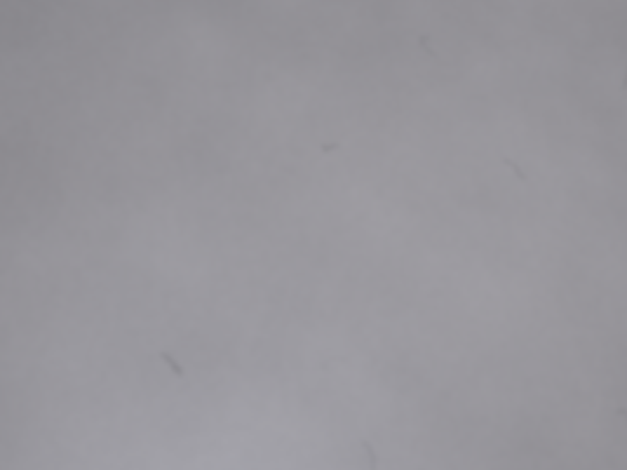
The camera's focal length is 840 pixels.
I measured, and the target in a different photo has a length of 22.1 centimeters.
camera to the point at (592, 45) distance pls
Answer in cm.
about 15 centimeters
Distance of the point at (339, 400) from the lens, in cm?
about 10.7 centimeters
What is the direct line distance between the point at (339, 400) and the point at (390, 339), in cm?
about 1.1 centimeters
